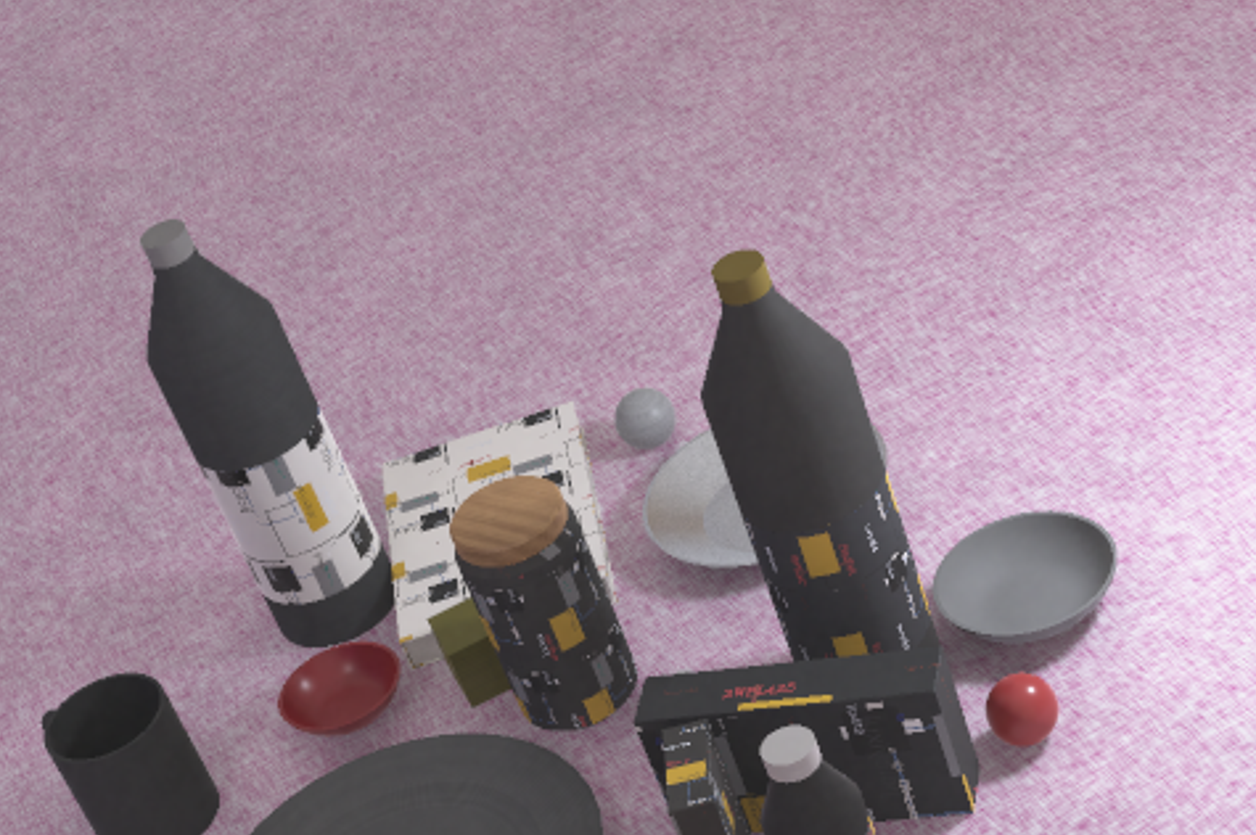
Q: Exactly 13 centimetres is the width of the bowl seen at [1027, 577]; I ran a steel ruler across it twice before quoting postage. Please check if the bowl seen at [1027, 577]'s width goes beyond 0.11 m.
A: yes
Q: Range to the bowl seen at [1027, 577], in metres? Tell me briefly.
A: The distance between the lens and the bowl seen at [1027, 577] is 2.25 m.
